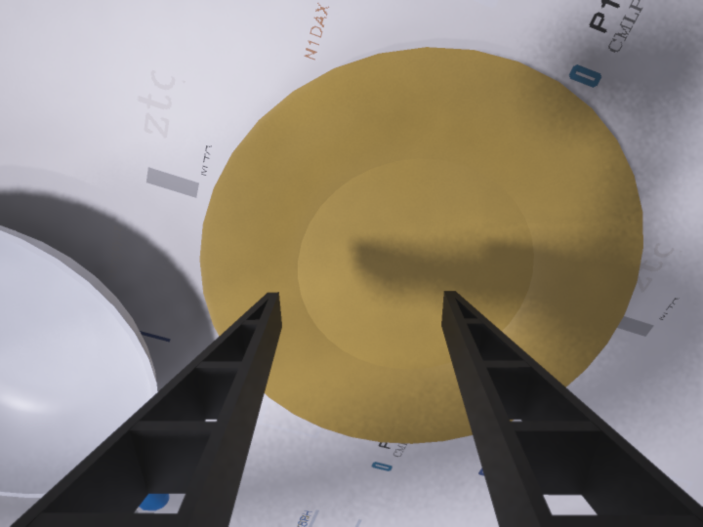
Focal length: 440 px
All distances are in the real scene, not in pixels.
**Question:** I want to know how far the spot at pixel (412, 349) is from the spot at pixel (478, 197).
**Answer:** 3.4 inches.

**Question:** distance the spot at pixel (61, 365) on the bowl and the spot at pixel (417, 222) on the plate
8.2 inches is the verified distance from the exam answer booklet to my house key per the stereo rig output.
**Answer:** 8 inches.

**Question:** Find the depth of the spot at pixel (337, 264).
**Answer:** 8.3 inches.

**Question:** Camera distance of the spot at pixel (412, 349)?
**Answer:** 9.1 inches.

